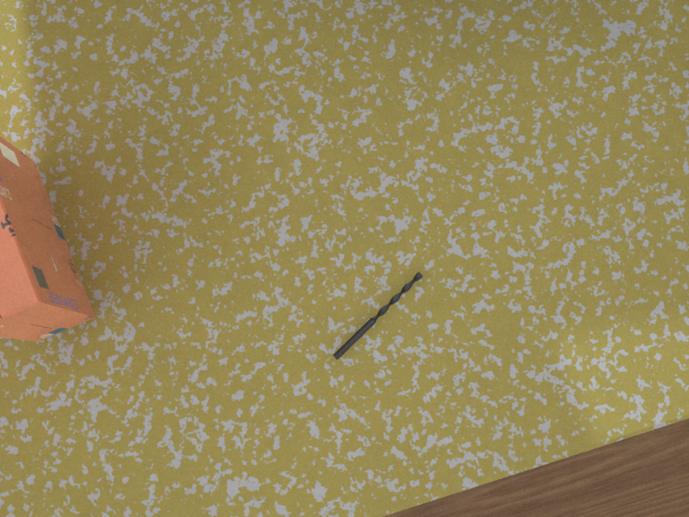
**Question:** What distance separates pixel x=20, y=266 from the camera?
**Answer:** Looks like 0.368 m.

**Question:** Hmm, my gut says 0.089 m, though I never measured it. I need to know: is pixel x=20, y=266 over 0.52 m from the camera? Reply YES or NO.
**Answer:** NO

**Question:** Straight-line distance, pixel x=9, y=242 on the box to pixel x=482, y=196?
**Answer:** That's roughly 0.207 m.

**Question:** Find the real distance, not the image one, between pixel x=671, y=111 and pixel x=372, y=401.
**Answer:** Around 0.192 m.

